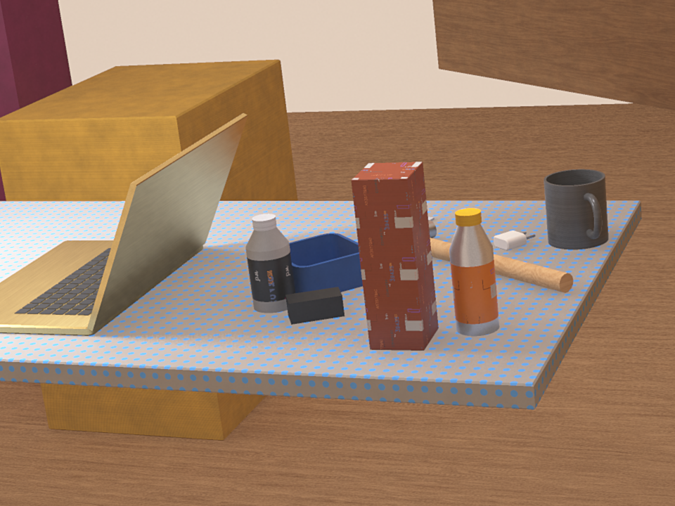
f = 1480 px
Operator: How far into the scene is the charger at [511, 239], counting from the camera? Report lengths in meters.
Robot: approx. 1.99 m
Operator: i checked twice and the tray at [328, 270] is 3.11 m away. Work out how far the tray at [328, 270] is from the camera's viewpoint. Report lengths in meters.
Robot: 3.11 m
